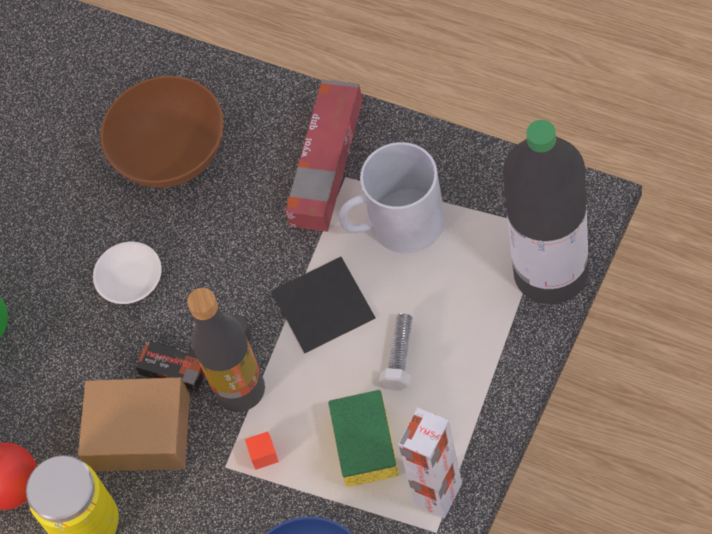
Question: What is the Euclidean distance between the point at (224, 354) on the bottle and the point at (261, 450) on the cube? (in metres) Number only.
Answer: 0.14

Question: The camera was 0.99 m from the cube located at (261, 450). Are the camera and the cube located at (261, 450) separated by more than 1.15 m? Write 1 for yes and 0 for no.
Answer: 0

